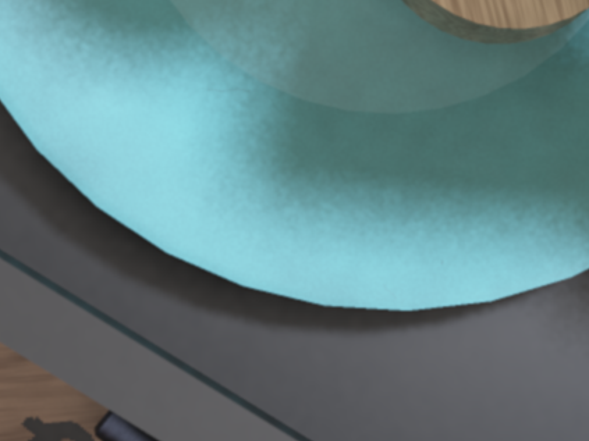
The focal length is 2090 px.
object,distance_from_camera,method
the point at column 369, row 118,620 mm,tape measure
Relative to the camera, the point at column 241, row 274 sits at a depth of 599 mm.
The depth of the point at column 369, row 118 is 620 mm.
